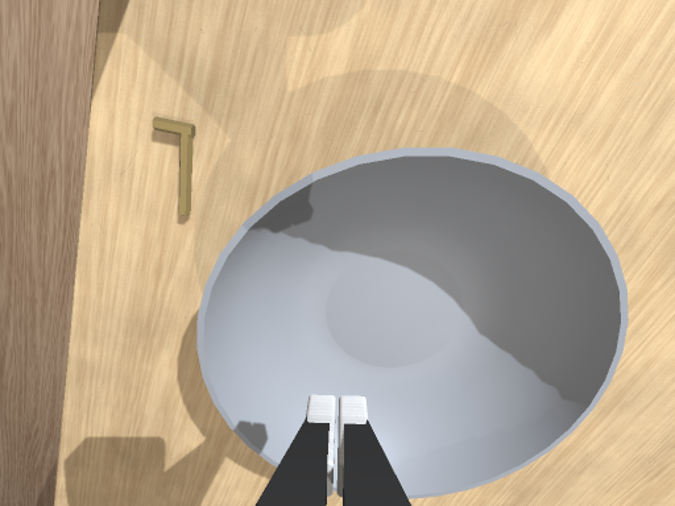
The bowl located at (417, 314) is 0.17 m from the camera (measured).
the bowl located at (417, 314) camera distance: 0.17 m
